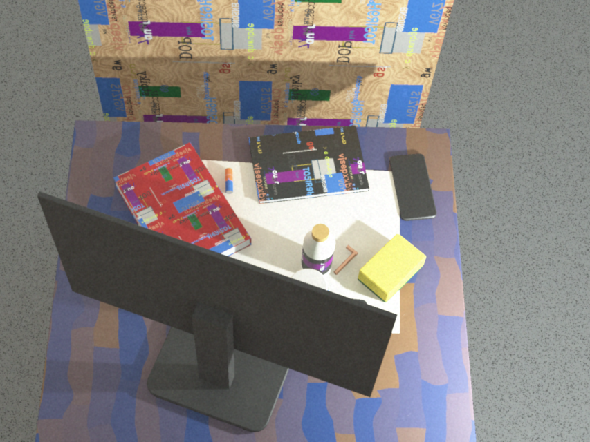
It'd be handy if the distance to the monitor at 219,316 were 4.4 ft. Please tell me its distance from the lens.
4.9 ft
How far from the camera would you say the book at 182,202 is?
6.2 ft
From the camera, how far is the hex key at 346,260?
6.1 ft
